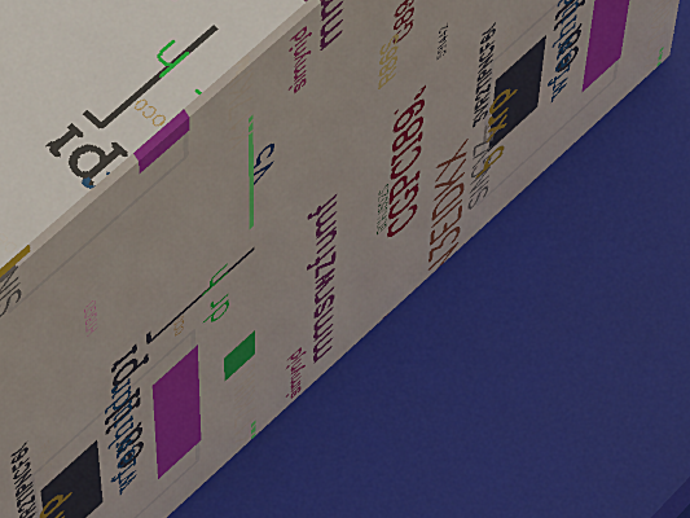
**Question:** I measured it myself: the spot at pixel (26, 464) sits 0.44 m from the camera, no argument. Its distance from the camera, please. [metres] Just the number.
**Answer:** 0.44

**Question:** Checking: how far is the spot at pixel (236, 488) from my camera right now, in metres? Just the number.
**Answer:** 0.49

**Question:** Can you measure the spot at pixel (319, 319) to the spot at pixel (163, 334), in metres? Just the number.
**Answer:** 0.04

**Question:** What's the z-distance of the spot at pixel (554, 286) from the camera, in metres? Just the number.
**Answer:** 0.51

